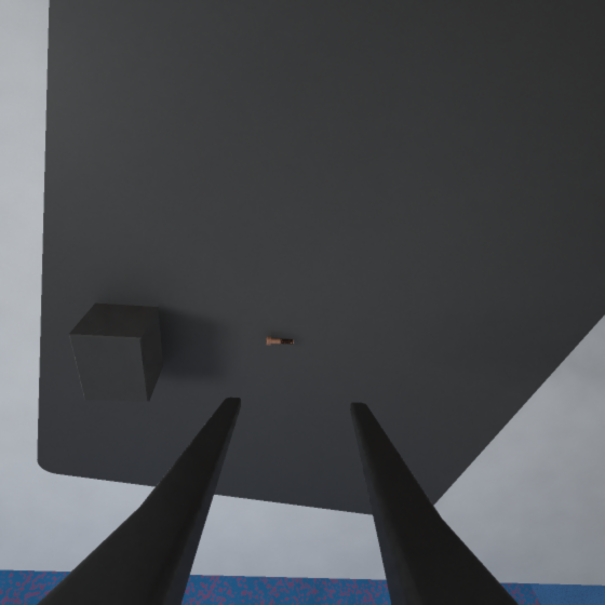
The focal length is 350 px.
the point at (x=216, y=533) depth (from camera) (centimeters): 35.2
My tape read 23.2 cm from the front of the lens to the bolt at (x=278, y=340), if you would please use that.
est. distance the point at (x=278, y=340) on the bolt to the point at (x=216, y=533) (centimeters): 24.8
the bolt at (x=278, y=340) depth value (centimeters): 23.2
